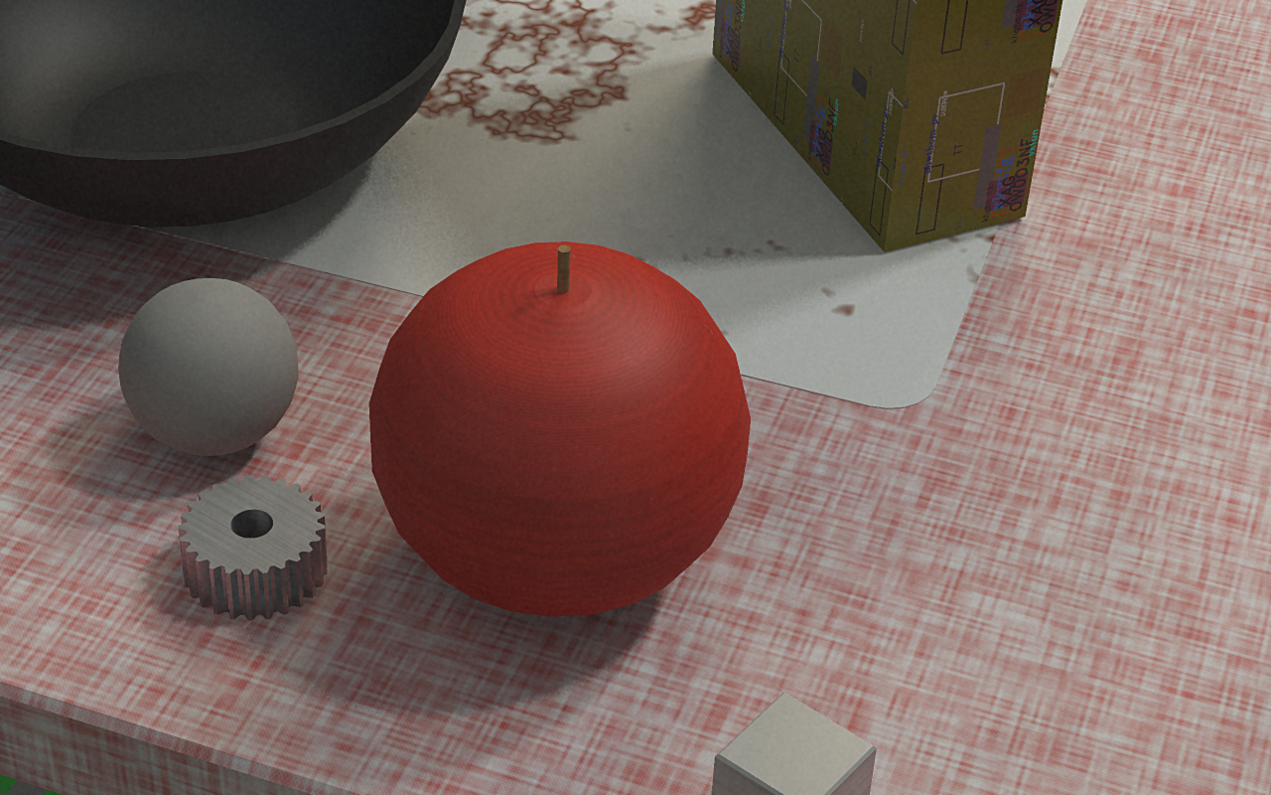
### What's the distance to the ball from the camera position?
Roughly 0.534 meters

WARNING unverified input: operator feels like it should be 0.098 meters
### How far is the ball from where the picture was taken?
Roughly 0.534 meters

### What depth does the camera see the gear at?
Roughly 0.518 meters

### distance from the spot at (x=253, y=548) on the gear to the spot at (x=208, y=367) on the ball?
Roughly 0.043 meters

